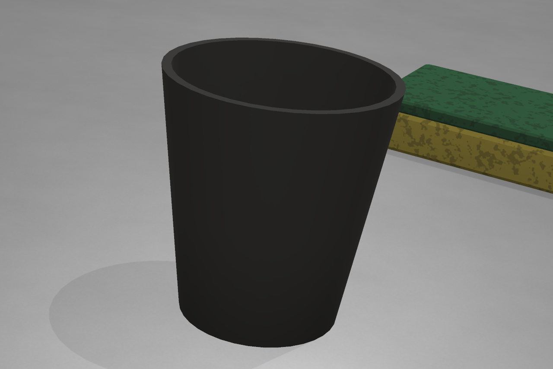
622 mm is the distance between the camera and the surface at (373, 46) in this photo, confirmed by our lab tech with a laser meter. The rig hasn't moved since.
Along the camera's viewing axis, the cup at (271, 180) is 292 mm out.
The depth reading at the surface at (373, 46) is 622 mm.
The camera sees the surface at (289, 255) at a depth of 304 mm.
